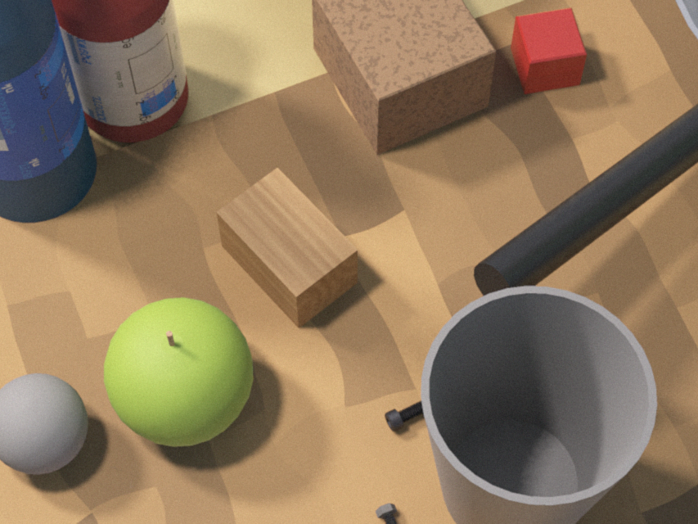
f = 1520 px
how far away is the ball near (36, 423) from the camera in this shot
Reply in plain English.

Measured from the camera, the ball near (36, 423) is 0.629 m away.

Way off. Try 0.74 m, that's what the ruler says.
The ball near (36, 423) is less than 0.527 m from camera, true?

nope

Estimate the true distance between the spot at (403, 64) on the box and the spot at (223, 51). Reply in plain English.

The 3D distance between the spot at (403, 64) on the box and the spot at (223, 51) comes to 0.131 m.

